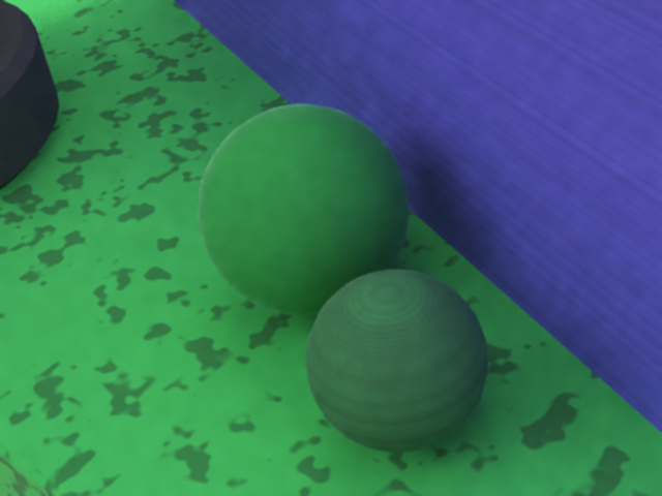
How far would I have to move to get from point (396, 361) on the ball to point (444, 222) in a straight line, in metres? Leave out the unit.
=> 0.091
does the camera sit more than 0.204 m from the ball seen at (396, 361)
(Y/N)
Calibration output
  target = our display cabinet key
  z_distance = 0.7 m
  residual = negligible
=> Y.
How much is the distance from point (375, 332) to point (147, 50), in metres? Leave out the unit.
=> 0.243
